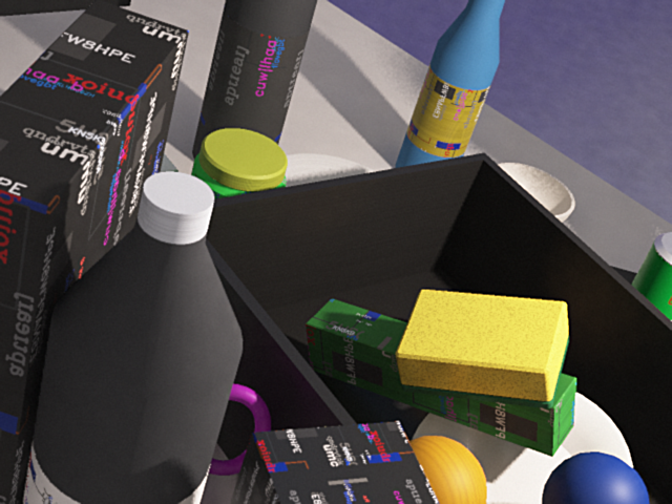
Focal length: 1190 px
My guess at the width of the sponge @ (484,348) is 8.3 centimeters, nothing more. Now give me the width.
I'd estimate 7.2 centimeters.
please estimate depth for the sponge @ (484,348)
About 76.8 centimeters from the camera.
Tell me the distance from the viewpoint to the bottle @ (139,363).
I'd say 50.9 centimeters.
